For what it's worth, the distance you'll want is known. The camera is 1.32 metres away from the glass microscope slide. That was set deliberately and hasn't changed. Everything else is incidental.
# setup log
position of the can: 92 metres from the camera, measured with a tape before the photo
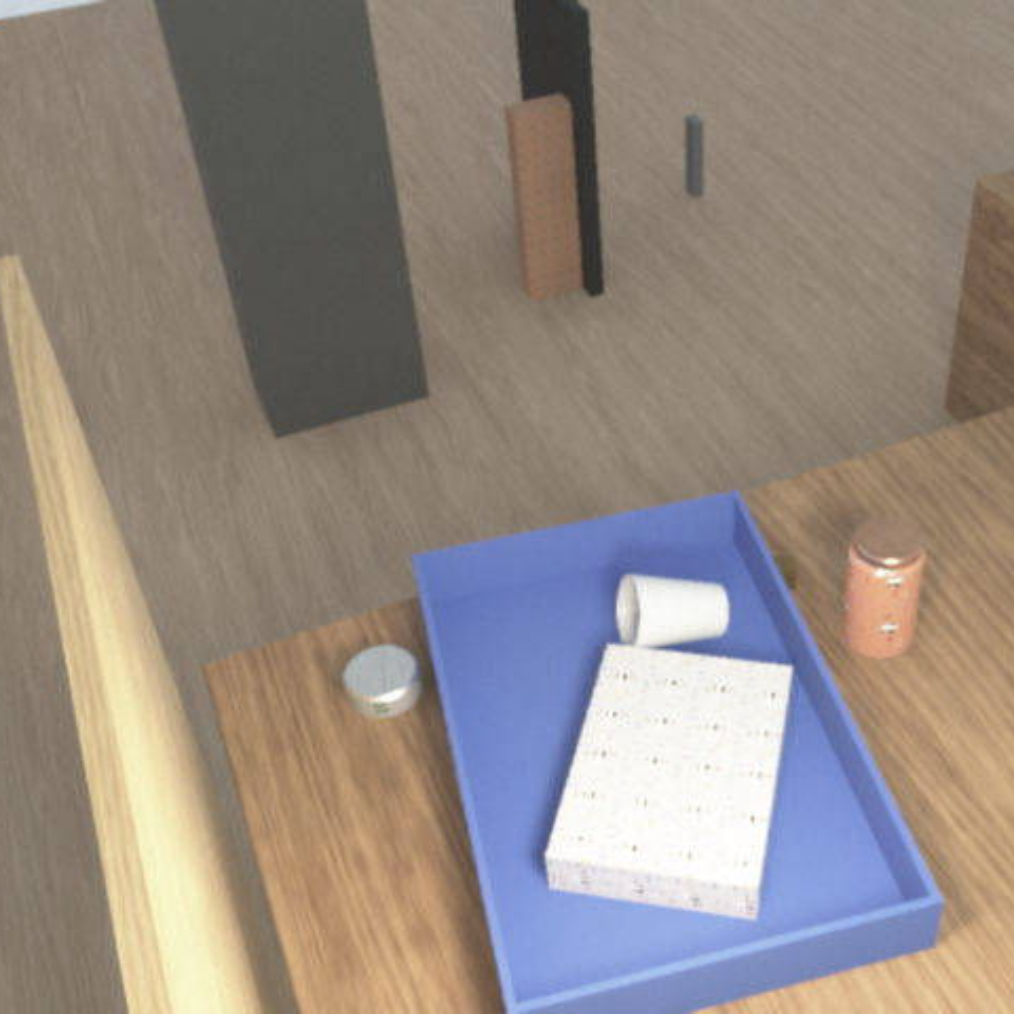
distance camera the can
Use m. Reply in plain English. Roughly 1.54 metres. The 92 metres figure must have the wrong number or unit.
